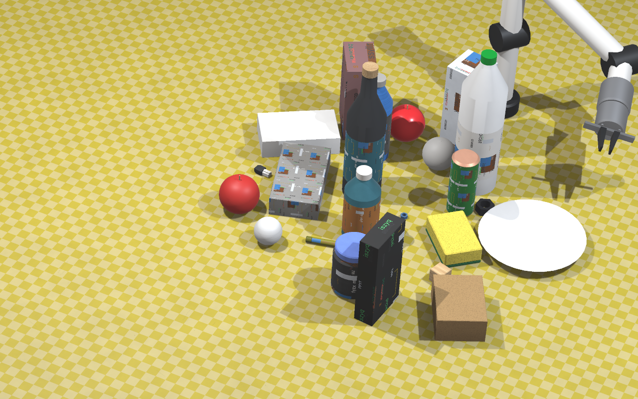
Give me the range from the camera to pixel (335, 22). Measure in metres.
4.2 meters.
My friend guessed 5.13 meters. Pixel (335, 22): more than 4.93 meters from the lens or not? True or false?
False.
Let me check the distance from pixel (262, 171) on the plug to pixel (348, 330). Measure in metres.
0.46 meters.
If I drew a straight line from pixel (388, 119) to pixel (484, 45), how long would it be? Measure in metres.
0.47 meters.
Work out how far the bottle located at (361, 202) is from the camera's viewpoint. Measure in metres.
3.59 meters.
